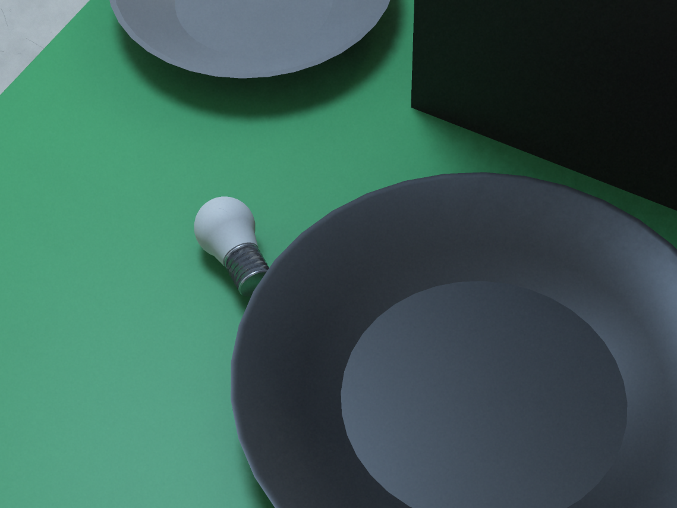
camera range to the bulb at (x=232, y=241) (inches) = 25.6
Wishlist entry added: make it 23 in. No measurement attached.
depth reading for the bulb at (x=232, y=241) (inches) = 25.6
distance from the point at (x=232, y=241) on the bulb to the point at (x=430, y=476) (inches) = 5.3
